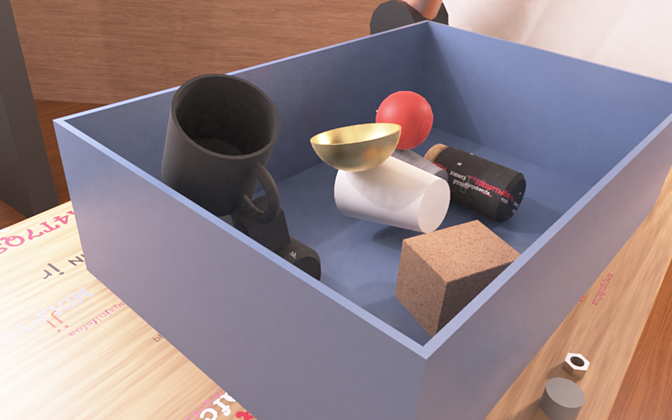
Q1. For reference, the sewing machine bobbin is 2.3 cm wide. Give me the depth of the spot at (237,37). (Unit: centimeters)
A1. 309.1

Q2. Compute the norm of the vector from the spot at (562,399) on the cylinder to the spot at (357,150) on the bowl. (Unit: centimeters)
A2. 28

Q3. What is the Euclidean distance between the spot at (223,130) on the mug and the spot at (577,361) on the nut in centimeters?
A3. 38.7

